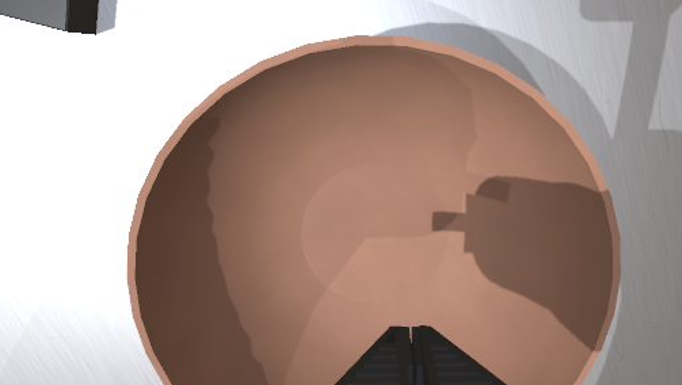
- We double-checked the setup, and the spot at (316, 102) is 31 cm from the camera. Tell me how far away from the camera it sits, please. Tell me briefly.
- That's 31 cm.
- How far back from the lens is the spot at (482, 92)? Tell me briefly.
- It's 27.5 cm away.
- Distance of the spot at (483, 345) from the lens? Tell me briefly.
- The camera is 34.4 cm from the spot at (483, 345).
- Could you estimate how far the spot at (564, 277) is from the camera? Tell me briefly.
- That's 30.2 cm.
